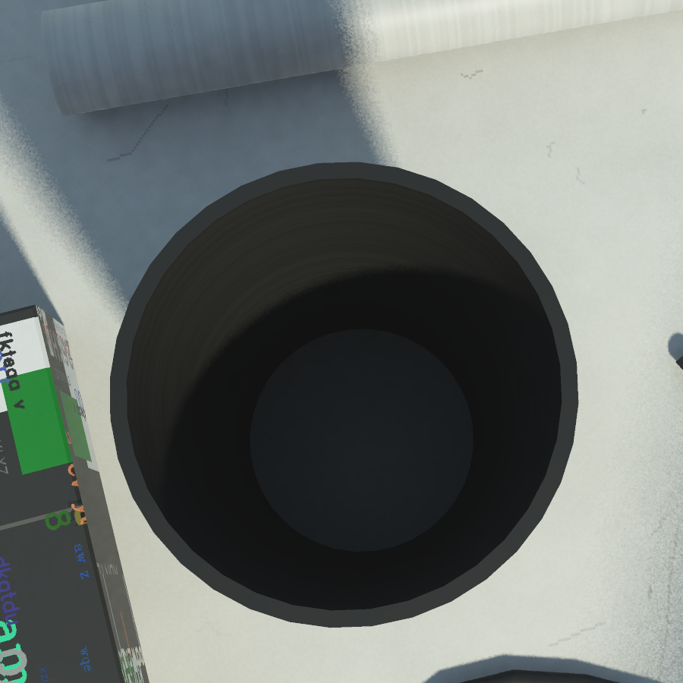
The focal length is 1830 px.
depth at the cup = 429 millimetres
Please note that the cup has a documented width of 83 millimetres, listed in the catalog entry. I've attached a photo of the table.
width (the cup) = 83 millimetres
